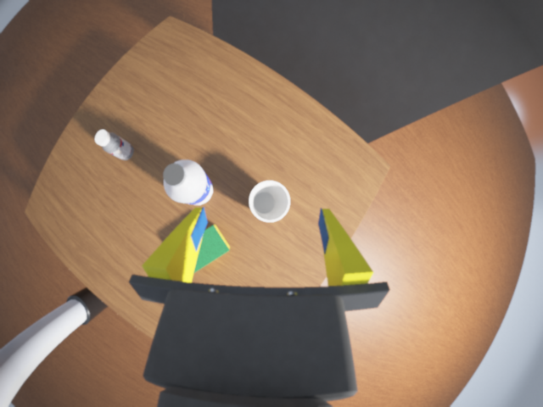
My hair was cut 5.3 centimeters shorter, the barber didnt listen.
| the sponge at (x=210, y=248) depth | 44.6 centimeters. |
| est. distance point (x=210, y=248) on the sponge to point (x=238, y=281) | 11.3 centimeters. |
